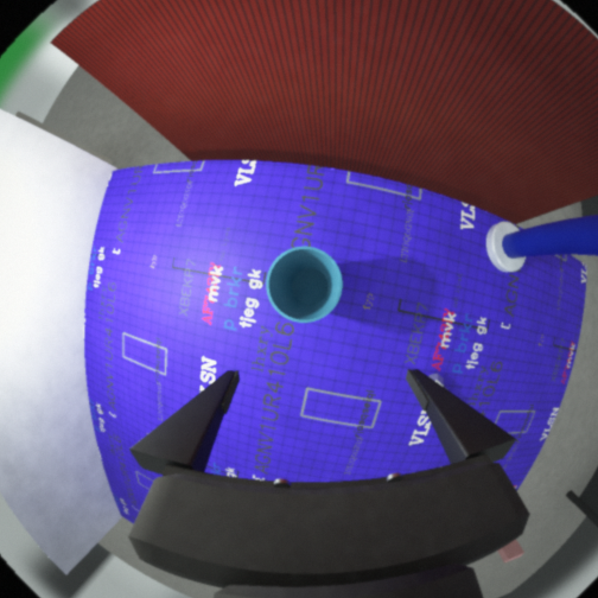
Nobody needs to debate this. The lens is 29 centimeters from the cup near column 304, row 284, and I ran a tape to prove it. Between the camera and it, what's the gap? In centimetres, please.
29
